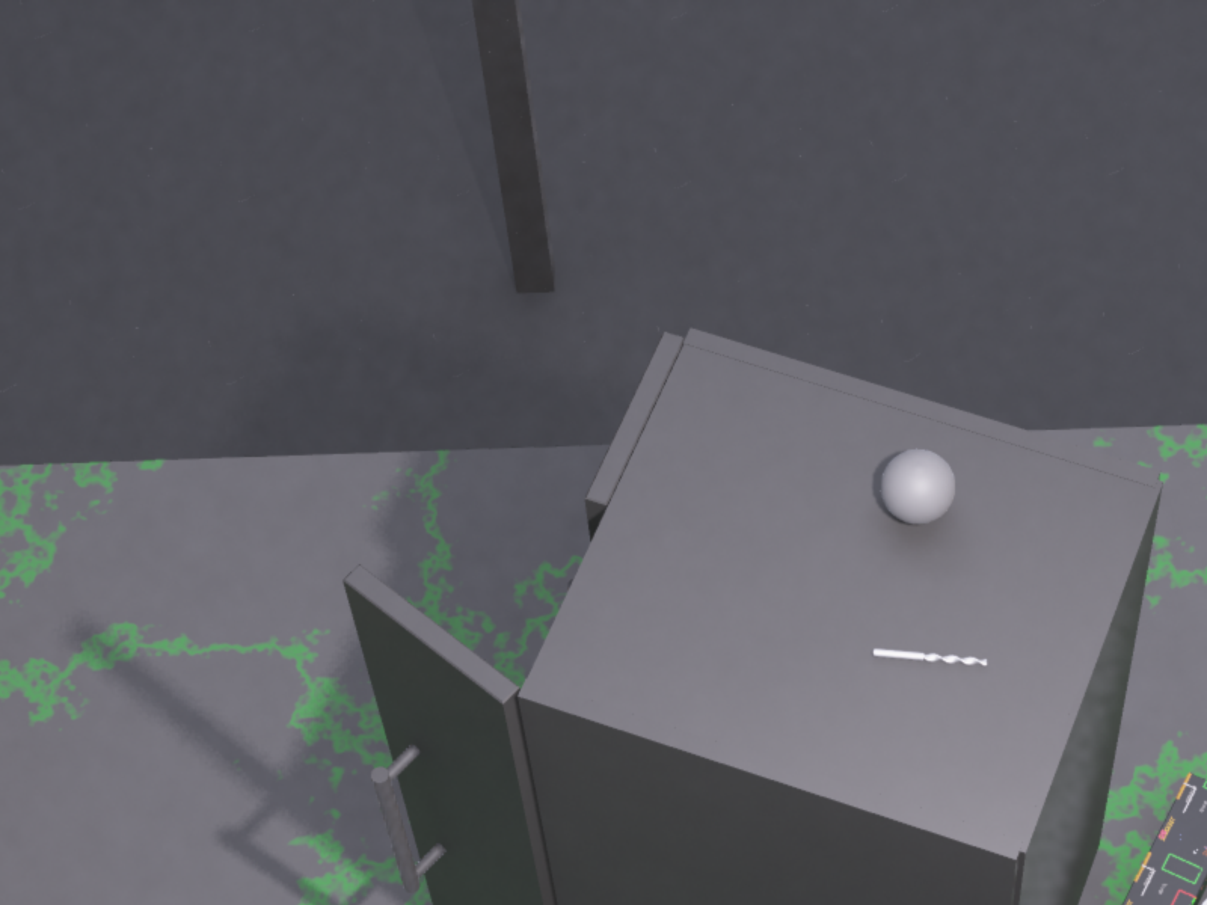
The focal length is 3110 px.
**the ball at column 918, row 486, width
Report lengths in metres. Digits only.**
0.04

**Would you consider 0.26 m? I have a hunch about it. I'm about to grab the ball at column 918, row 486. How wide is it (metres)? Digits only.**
0.04

